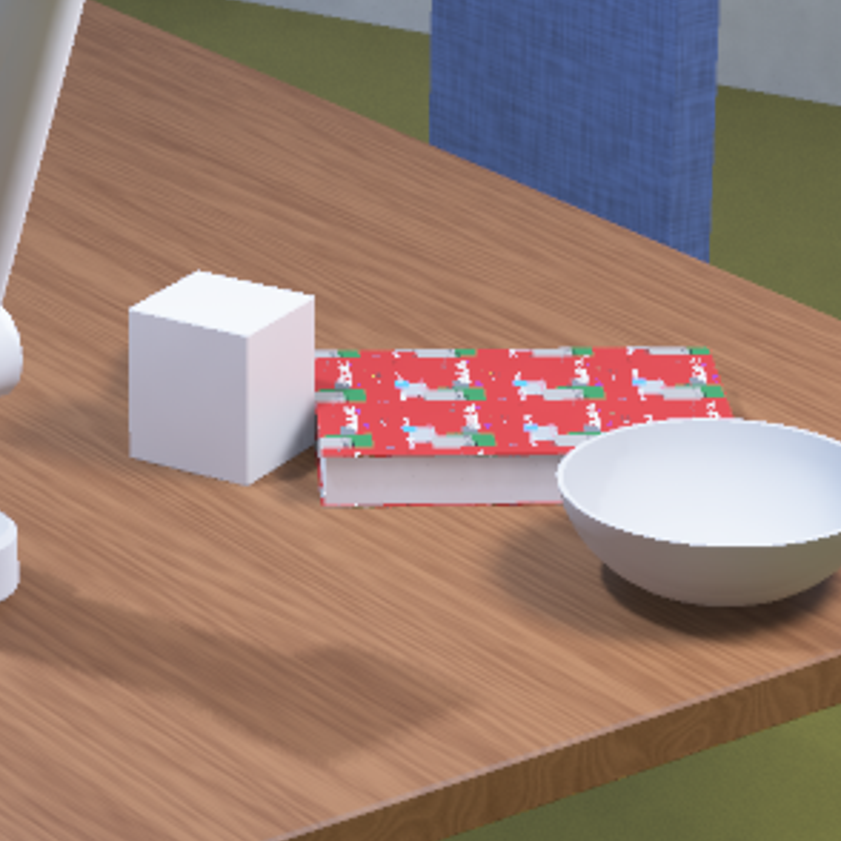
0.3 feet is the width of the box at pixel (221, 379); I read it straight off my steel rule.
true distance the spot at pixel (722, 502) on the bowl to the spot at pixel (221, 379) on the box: 0.8 feet.
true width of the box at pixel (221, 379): 0.3 feet.
